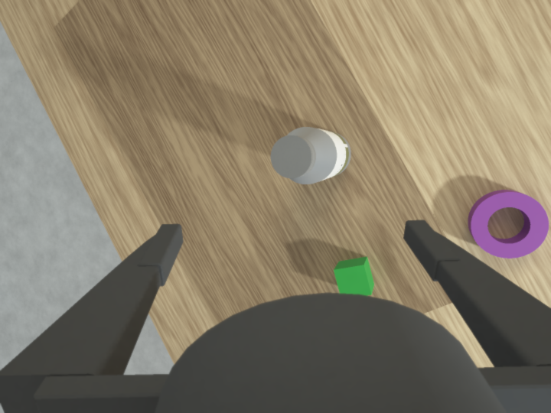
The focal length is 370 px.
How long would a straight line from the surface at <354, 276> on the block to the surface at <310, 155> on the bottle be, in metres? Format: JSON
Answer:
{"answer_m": 0.155}
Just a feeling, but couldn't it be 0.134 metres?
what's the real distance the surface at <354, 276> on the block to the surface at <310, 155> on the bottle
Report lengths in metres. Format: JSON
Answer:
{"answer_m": 0.155}
